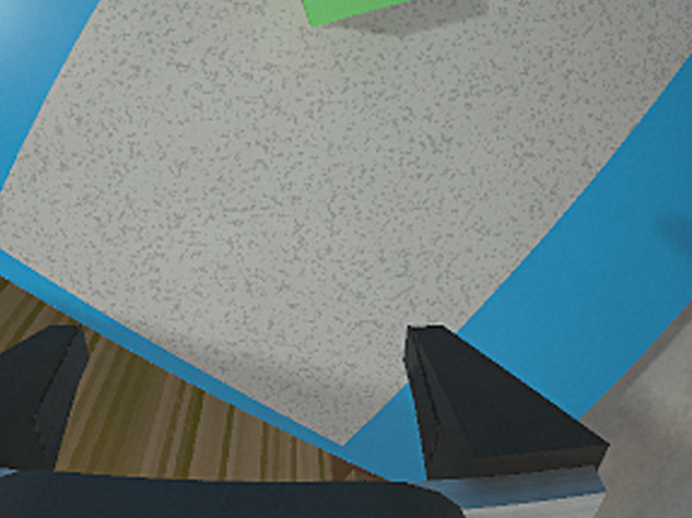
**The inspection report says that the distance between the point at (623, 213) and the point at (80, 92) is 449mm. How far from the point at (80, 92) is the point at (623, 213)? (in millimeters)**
449

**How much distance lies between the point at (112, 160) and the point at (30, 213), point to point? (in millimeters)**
88

